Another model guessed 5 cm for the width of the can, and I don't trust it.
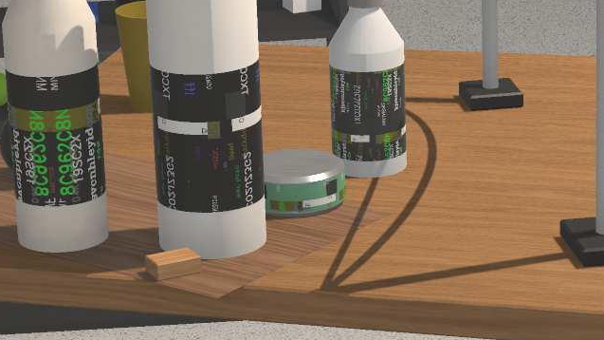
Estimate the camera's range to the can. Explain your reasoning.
True size ≈ 6.9 cm
Edge pixels: (265, 183), (344, 181)
Apparent size = √((344 - 265)² + (183 - 181)²) = 79 px
Focal length ≈ 2450 px
Depth = focal length × true size / apparent size = 2450 × 6.9 / 79 = 214.0 cm
